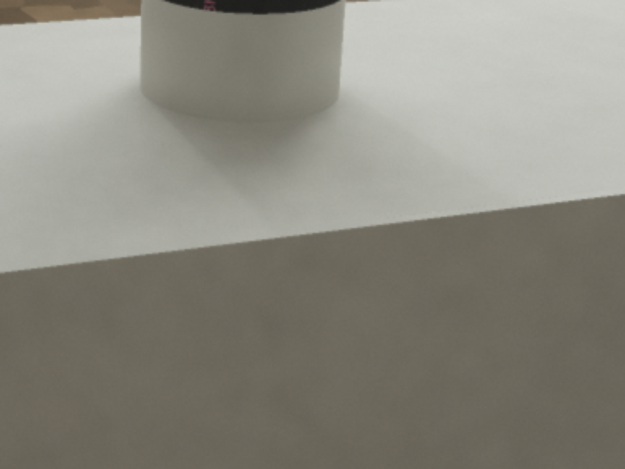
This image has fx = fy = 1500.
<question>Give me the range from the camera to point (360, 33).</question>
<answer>around 646 mm</answer>
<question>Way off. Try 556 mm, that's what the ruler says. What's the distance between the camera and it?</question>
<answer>556 mm</answer>
